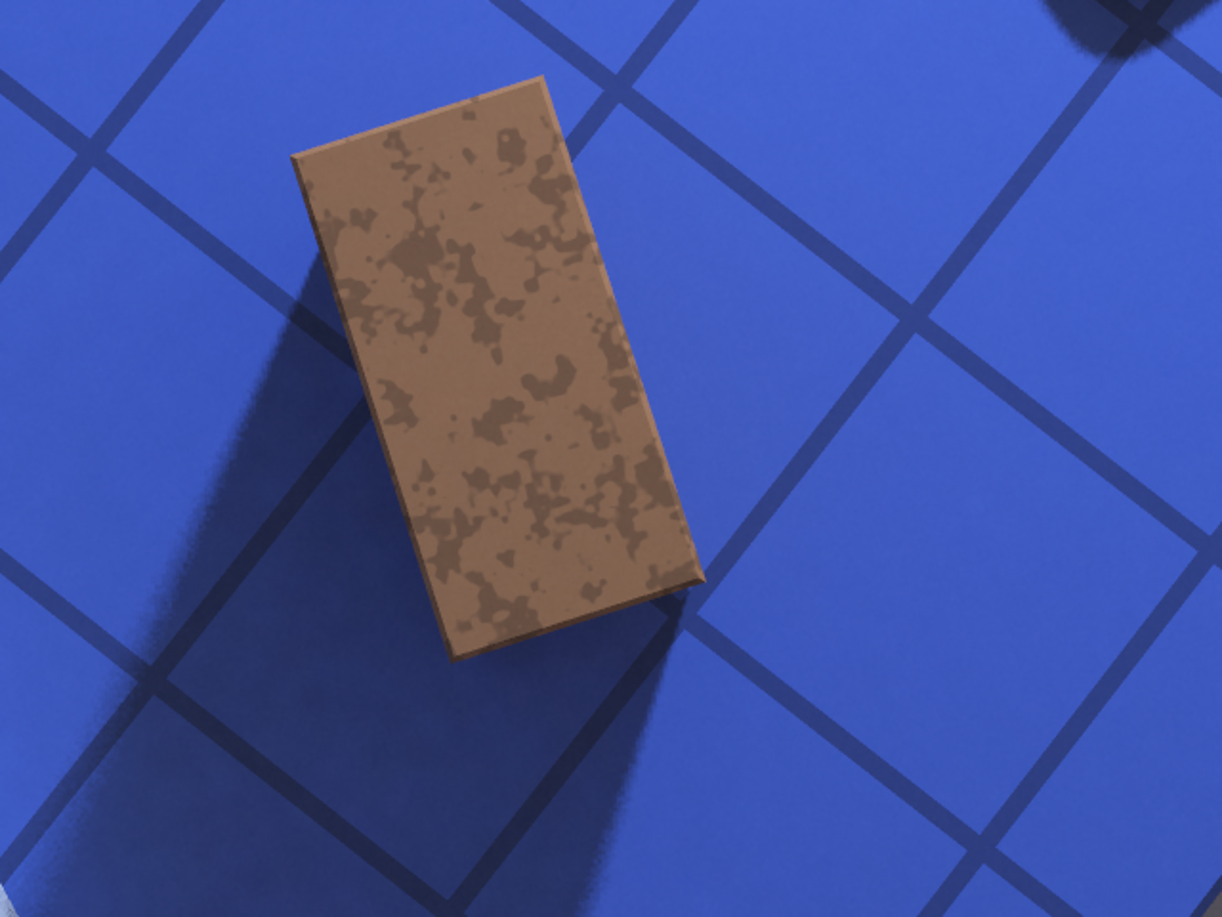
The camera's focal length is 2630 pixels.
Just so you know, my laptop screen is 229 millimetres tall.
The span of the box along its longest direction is 69 millimetres.
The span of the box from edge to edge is 34 millimetres.
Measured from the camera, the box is 339 millimetres away.
